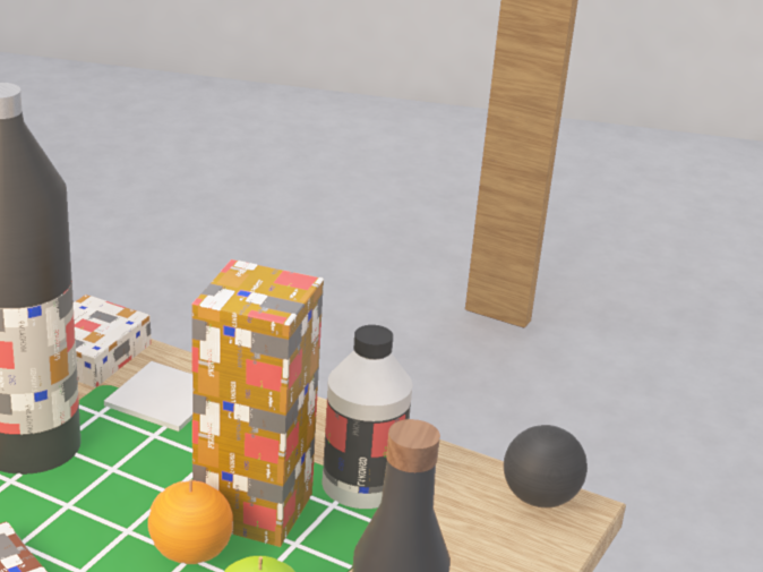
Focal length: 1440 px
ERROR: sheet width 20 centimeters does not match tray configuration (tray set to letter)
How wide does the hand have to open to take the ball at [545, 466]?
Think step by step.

Depth ≈ 113.5 cm
Endpoints: (504, 466), (586, 466)
Size in pixels = 586 − 504 = 82 px
Actual size = depth × size in pixels ÷ focal length = 113.5 × 82 ÷ 1440 = 6.5 cm
